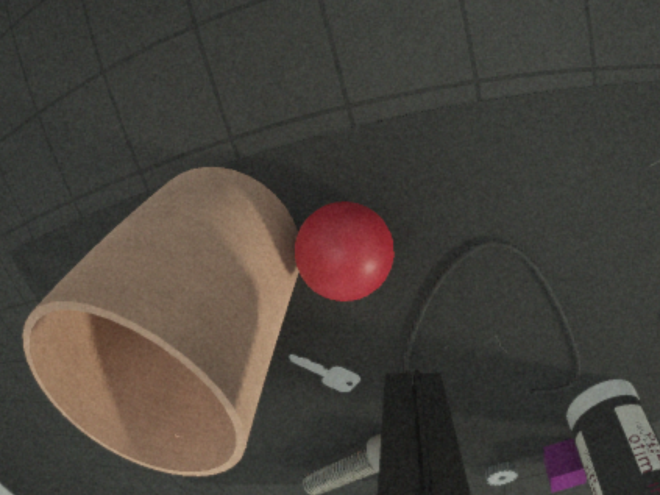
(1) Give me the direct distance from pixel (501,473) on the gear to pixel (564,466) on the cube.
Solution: Just about 5.4 centimeters.
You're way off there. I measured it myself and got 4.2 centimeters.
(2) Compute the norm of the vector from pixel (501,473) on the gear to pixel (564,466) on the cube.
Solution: I get 4.2 centimeters.
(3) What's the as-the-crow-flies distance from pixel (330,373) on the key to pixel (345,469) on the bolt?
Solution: I get 7 centimeters.
